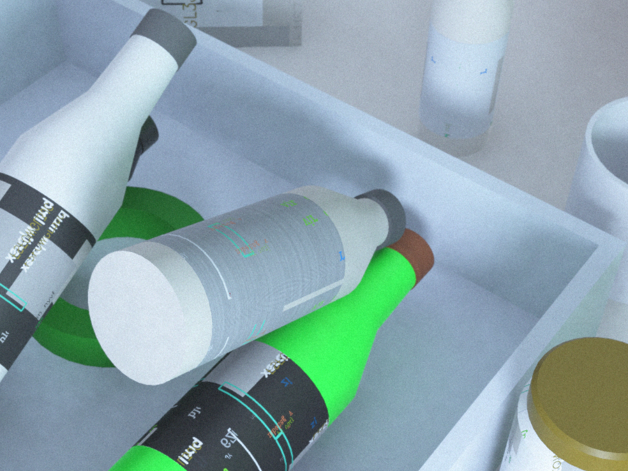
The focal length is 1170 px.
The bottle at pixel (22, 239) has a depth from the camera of 53.5 cm.
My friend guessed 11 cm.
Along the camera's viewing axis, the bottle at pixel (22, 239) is 53.5 cm out.
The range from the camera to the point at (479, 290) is 65.3 cm.
